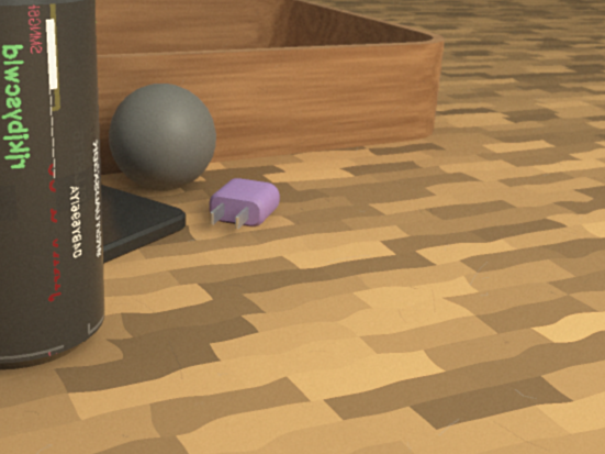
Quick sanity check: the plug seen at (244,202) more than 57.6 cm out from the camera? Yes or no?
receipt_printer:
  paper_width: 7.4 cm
no
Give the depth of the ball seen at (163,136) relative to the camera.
The camera is 42.4 cm from the ball seen at (163,136).
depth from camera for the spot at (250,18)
Its depth is about 77.3 cm.
